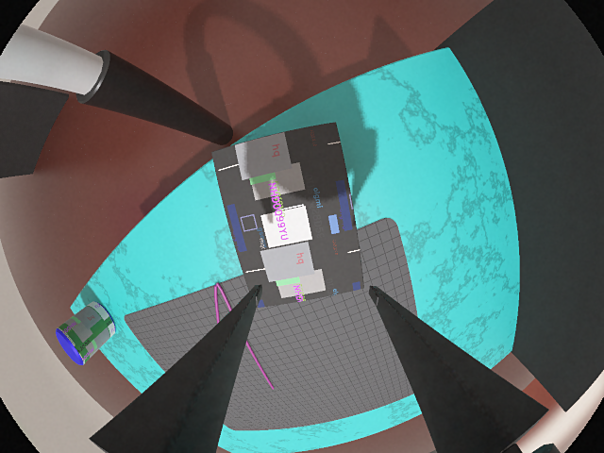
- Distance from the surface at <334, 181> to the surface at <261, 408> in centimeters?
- 40.5 centimeters.
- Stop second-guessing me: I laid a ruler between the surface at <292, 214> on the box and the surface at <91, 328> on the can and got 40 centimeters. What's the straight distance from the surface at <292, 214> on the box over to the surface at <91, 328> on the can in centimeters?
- 40 centimeters.
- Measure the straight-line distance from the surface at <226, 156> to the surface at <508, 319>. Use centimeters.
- 57.3 centimeters.
